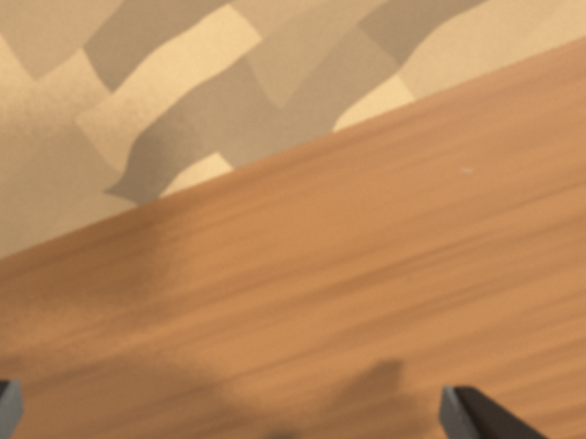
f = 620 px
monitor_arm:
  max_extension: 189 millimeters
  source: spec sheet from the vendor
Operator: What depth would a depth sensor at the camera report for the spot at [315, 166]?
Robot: About 116 millimeters
